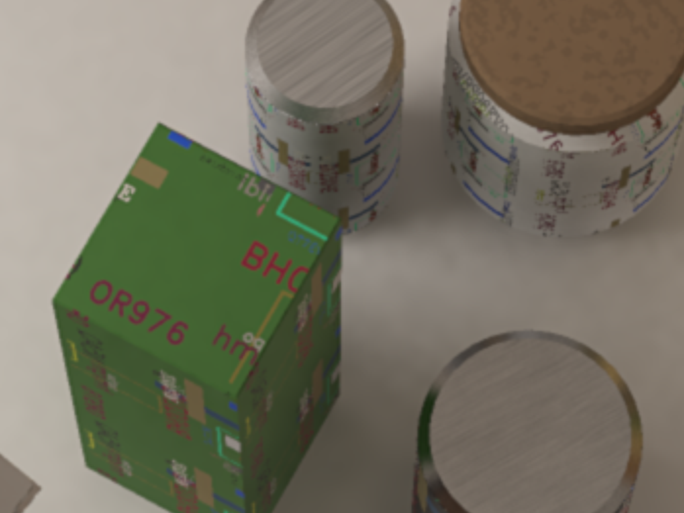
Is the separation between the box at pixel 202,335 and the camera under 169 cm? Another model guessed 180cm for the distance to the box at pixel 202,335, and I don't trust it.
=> yes
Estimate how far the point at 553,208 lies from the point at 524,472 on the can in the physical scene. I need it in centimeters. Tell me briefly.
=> Just about 13 cm.
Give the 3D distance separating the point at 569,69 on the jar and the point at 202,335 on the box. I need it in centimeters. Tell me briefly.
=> 19 cm or so.
